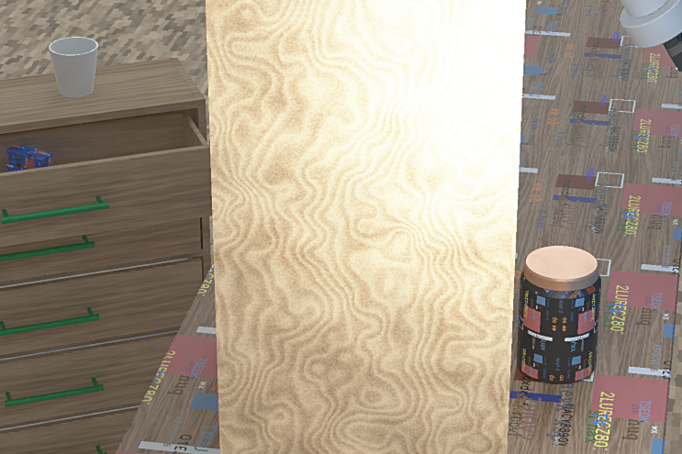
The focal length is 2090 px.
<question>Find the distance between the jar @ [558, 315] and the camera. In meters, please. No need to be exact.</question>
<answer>2.2 m</answer>
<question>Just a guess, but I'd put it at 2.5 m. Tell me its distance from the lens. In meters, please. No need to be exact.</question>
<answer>2.2 m</answer>
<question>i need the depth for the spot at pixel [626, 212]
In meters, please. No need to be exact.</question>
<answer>2.6 m</answer>
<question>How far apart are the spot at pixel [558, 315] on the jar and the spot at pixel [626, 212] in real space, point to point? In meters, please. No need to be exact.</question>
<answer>0.4 m</answer>
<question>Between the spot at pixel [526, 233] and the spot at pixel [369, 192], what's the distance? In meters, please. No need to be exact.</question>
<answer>0.8 m</answer>
